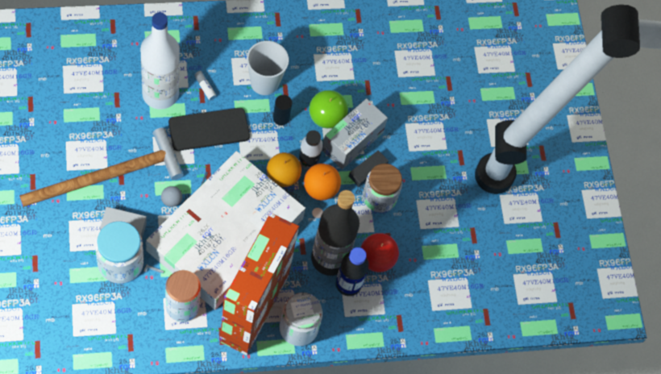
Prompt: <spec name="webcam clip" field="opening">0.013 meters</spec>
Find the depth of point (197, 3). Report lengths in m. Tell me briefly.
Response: Depth: 3.1 meters.

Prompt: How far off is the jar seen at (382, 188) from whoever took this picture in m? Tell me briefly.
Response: Maybe 2.9 meters.

